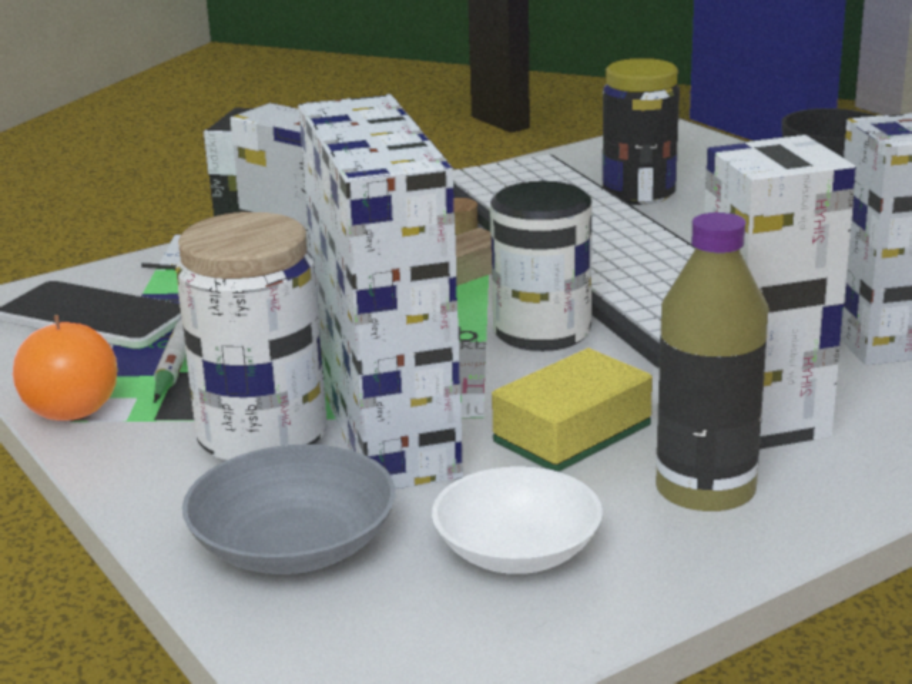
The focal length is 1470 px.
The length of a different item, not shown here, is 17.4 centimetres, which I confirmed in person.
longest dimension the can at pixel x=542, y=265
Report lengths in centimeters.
12.5
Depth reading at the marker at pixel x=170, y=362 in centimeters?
105.3
